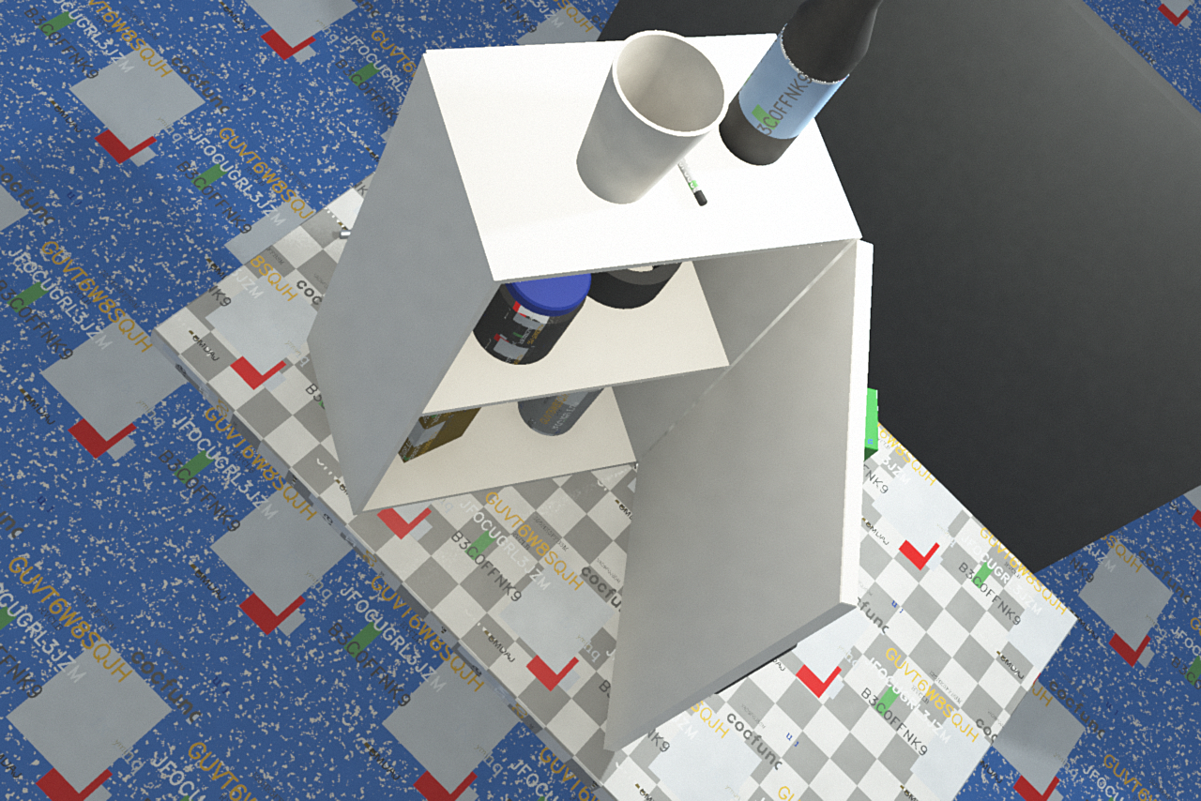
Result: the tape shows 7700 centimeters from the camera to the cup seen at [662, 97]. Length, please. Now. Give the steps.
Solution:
7700 centimeters can't be right, so I'll go by the picture.
Distance from the camera ≈ 111.7 cm
Opposite edges: (579, 175), (703, 51)
Apparent span = sqrt((703 - 579)^2 + (175 - 51)^2) = 175 px
Focal length ≈ 1520 px
True span = distance from the camera * apparent span / focal length = 111.7 * 175 / 1520 = 12.9 cm
